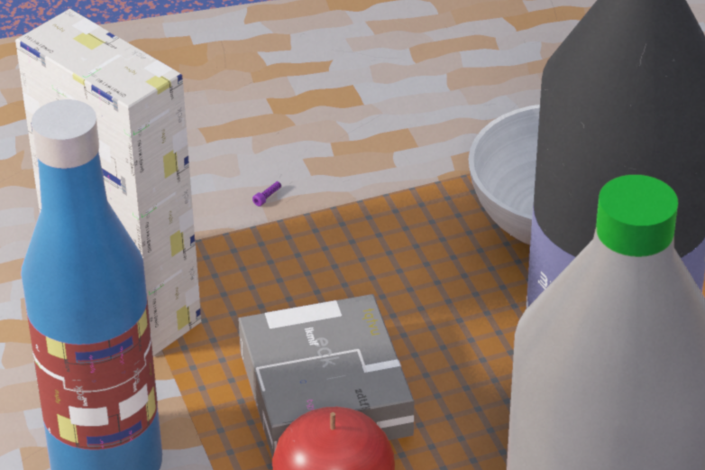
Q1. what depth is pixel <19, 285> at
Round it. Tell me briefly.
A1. Pixel <19, 285> sits 48 inches from the camera.

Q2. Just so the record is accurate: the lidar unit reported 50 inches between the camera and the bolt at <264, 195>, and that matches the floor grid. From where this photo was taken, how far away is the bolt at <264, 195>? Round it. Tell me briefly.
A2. Measured from the camera, the bolt at <264, 195> is 50 inches away.

